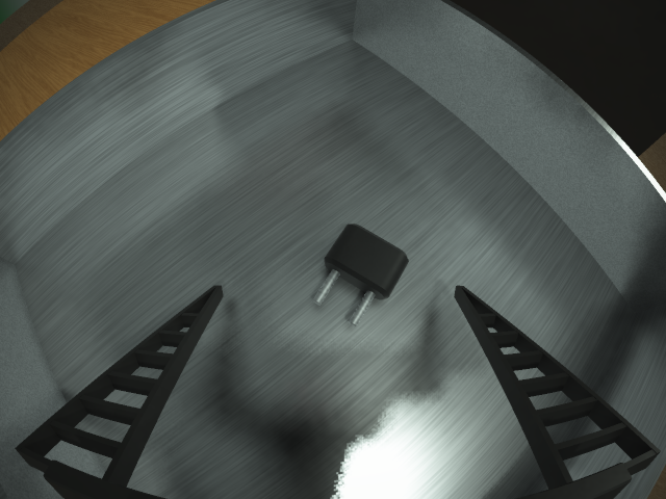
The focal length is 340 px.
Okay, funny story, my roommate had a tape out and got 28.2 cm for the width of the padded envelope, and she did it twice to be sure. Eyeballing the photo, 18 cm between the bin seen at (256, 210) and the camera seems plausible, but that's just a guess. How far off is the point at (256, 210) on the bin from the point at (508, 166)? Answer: Estimated: 16.1 cm.
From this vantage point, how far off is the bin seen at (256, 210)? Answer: Around 17.6 cm.
